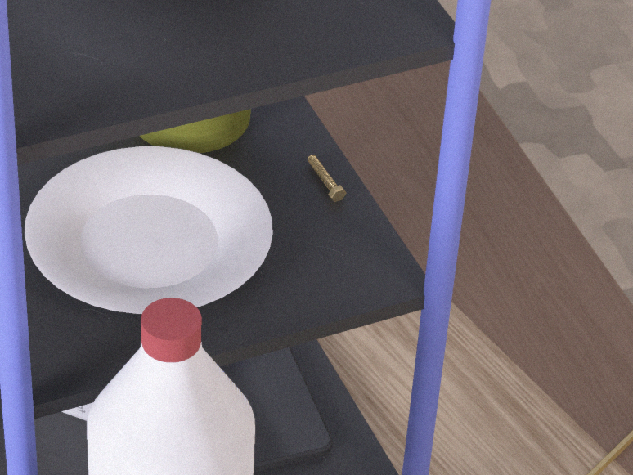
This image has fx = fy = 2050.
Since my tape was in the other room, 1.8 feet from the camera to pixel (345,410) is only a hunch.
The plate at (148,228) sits 4 feet from the camera.
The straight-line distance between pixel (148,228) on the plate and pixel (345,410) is 0.8 feet.
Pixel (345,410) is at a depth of 4.5 feet.
